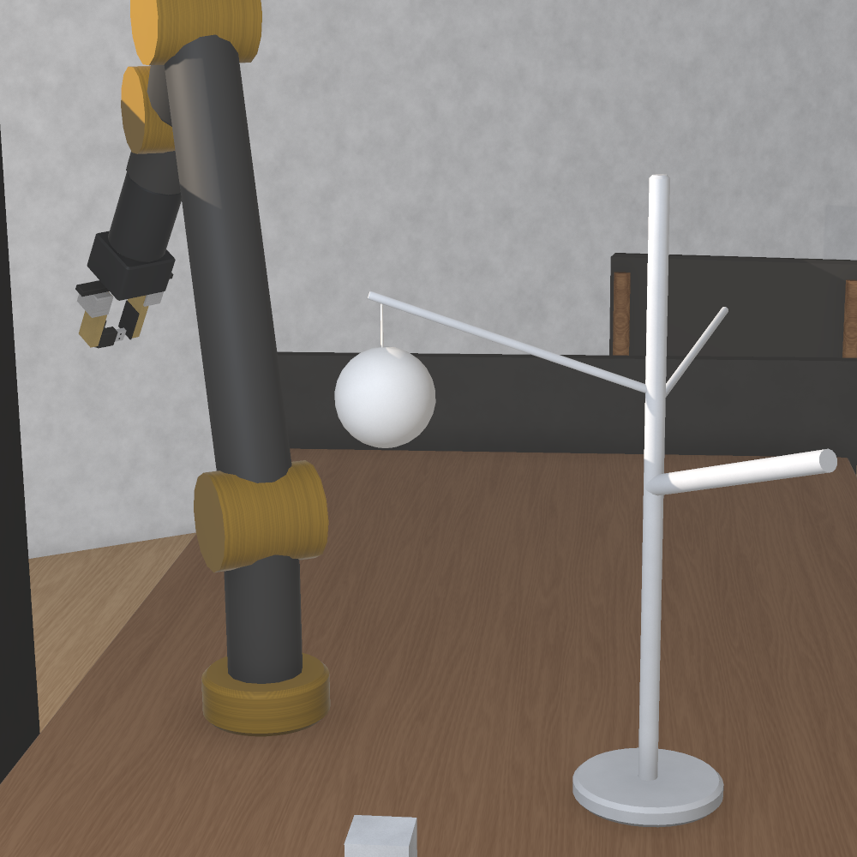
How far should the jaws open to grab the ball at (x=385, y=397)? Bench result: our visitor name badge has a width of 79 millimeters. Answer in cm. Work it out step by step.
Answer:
Distance from the camera ≈ 114.2 cm
Endpoints: (335, 397), (434, 397)
Size in pixels = 434 - 335 = 99 px
Focal length ≈ 1800 px
True size = distance from the camera · size in pixels / focal length = 114.2 · 99 / 1800 = 6.3 cm
